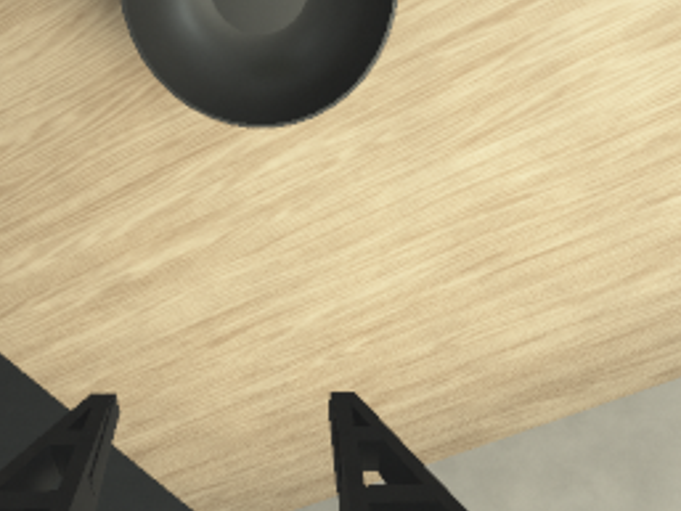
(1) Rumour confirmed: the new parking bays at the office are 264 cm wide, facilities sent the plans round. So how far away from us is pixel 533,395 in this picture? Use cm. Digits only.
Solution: 72.8
